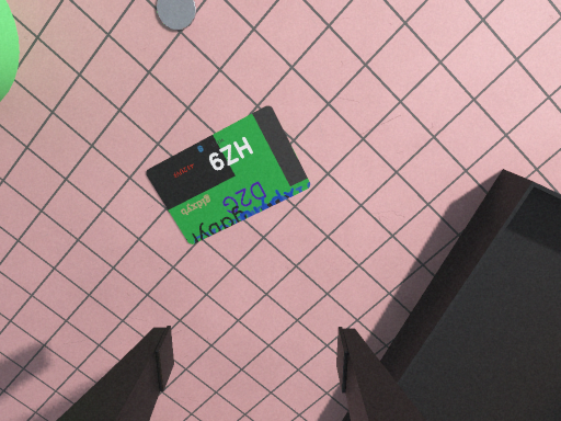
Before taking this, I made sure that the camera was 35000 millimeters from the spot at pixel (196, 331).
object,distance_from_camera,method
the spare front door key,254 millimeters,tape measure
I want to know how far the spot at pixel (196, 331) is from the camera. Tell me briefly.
Roughly 271 millimeters. The 35000 millimeters figure must have the wrong number or unit.
